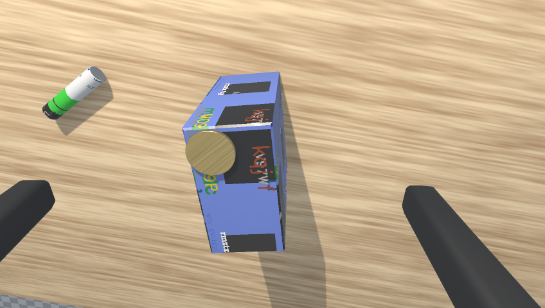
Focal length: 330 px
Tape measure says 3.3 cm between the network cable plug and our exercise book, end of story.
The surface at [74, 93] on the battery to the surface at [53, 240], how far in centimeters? 13.9 cm.
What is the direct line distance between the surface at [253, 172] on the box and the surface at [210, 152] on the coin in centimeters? 1.9 cm.
